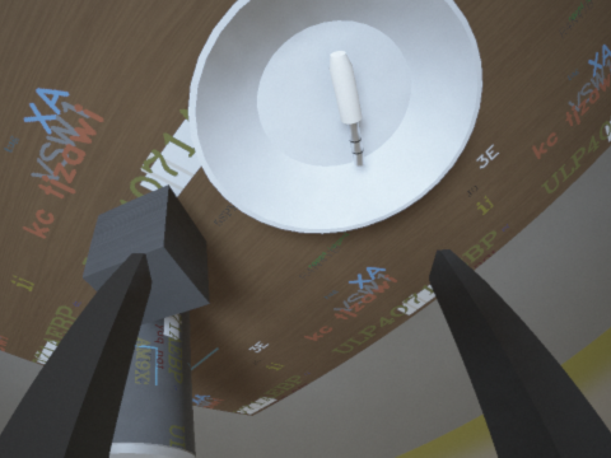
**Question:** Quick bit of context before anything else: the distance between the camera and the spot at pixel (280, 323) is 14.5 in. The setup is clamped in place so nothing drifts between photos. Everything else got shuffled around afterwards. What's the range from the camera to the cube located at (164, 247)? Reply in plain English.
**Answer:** That's 7.7 in.

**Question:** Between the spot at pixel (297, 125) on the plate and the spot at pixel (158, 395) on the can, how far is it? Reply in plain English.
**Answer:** Straight line: 7.6 in.

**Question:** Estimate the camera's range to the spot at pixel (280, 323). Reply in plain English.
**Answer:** 14.5 in, going by the figure you gave.

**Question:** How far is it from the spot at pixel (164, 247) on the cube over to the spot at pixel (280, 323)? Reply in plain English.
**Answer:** I get 7.8 in.

